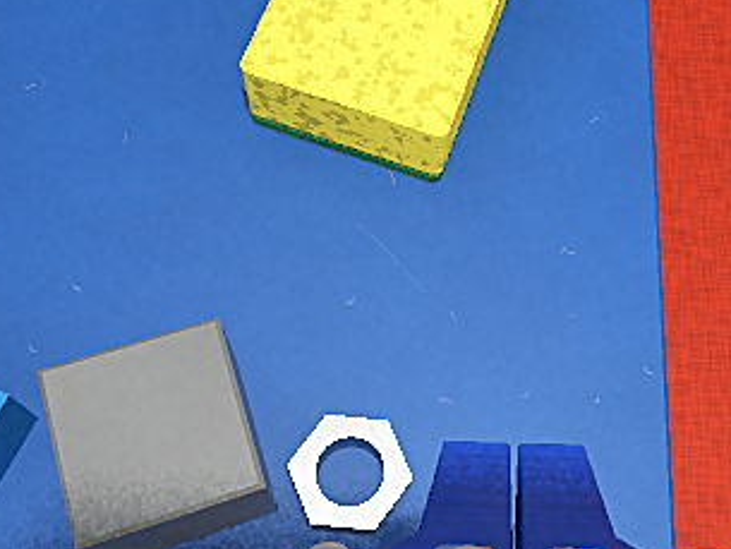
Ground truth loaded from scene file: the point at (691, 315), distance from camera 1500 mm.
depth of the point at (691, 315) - 1500 mm
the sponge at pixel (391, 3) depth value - 481 mm
